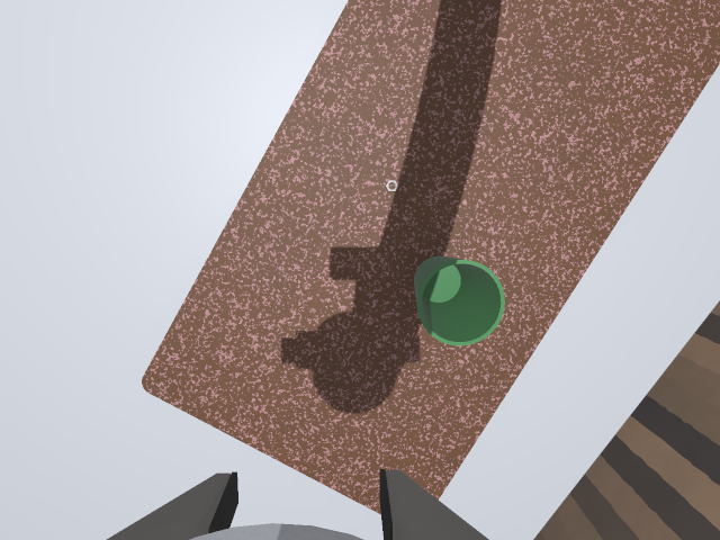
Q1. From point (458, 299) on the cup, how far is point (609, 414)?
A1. 19.7 cm.

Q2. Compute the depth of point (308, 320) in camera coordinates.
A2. 50.3 cm.

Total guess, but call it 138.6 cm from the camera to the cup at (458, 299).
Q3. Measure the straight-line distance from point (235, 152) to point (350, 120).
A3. 10.6 cm.

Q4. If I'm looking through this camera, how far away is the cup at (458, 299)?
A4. 48.5 cm.

